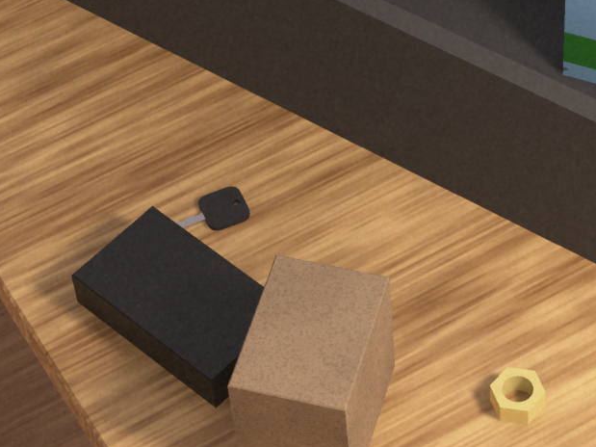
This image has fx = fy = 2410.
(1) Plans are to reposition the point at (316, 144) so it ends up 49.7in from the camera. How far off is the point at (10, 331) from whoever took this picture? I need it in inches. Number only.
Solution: 92
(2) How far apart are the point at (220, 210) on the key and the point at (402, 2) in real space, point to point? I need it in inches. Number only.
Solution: 7.4
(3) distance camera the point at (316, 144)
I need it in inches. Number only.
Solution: 55
